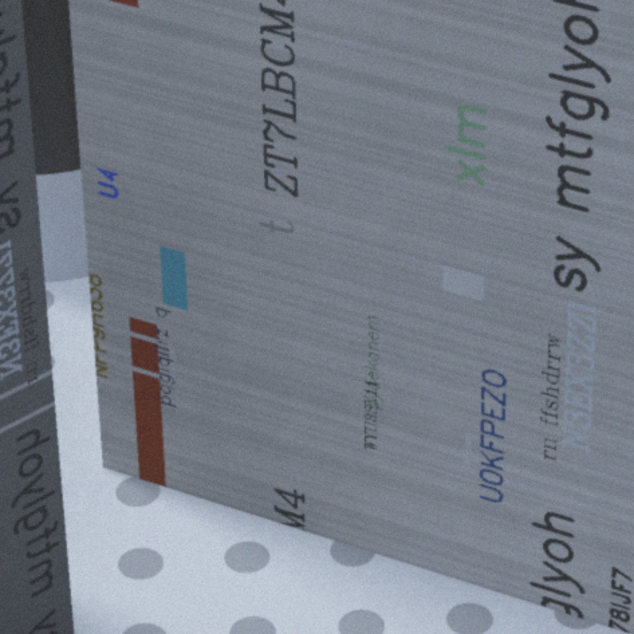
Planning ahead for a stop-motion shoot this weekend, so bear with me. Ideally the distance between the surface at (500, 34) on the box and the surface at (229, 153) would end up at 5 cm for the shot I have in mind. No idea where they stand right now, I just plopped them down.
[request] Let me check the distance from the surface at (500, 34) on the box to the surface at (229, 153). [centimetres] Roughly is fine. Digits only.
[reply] 9
